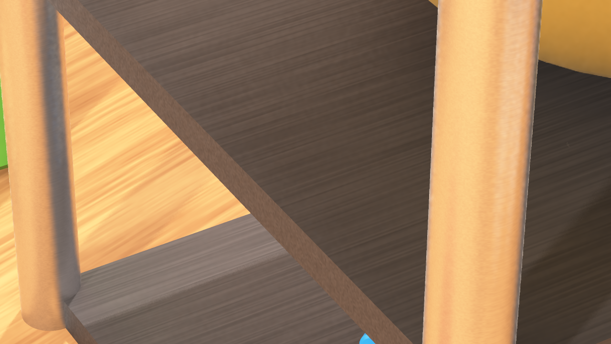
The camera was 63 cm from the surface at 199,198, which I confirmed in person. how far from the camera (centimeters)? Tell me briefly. The camera is 63 cm from the surface at 199,198.
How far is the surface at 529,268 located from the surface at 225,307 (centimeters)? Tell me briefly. It comes to 16 cm.
